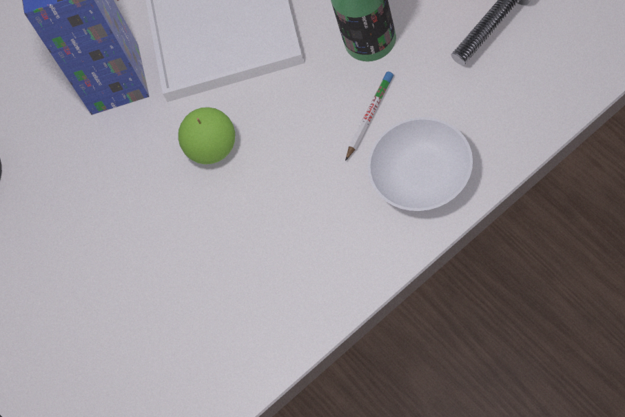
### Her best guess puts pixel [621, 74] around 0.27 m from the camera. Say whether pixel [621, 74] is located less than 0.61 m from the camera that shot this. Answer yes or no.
no

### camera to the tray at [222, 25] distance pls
around 1.62 m

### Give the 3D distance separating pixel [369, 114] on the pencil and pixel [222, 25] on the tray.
around 0.23 m

